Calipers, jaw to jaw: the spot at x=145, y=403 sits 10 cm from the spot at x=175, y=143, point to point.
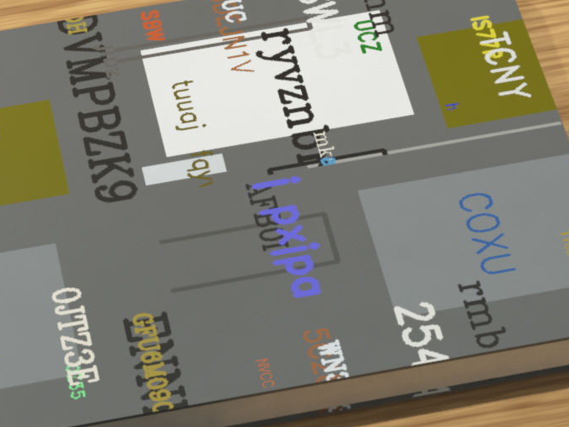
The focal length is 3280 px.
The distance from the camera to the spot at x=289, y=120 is 93 cm.
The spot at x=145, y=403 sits 86 cm from the camera.
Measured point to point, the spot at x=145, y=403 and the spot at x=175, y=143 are 10 cm apart.
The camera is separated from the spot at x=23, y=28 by 97 cm.
